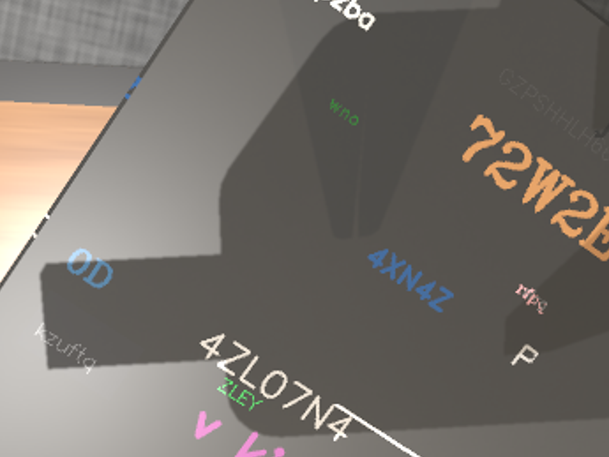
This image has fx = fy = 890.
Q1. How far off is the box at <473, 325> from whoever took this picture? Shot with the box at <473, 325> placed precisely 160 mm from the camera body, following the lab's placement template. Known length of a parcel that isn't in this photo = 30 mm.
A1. It's 160 mm, as stated.

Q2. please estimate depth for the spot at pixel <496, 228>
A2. It's 156 mm away.

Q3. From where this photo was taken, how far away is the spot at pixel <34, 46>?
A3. It's 198 mm away.

